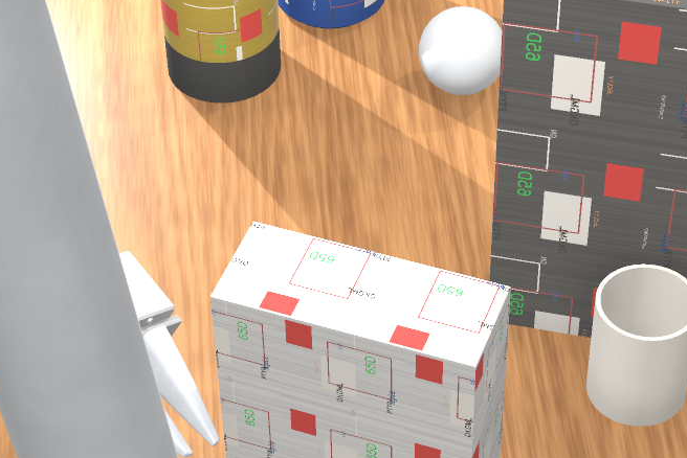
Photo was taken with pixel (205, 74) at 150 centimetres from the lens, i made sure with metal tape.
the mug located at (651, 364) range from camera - 124.5 centimetres
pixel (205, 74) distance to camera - 150 centimetres
